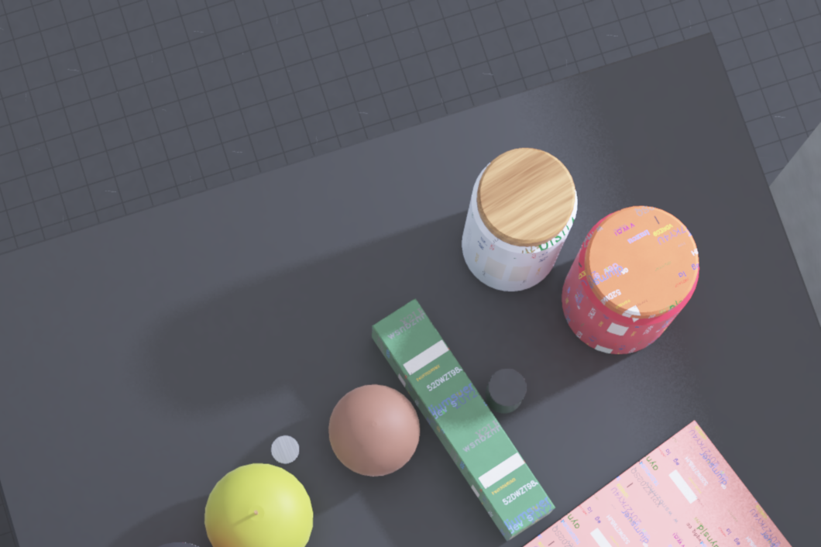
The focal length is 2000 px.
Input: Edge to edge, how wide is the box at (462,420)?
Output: Around 4 cm
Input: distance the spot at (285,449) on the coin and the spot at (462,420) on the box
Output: Around 14 cm
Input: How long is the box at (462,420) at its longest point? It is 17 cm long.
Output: 17 cm
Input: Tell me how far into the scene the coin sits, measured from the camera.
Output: Around 138 cm
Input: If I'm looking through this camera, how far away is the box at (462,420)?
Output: Around 134 cm
